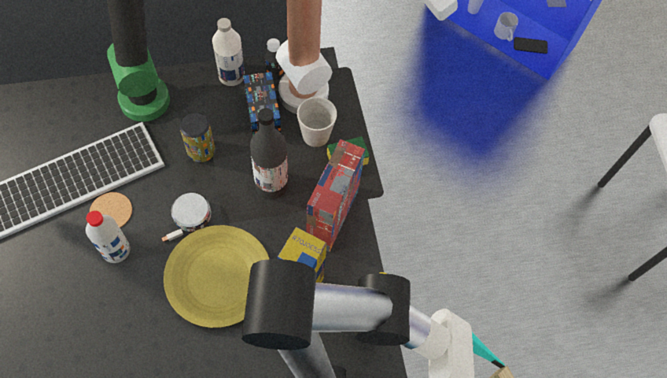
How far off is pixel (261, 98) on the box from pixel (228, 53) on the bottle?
0.13 m
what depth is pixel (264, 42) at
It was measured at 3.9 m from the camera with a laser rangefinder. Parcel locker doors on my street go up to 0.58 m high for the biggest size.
3.9 m
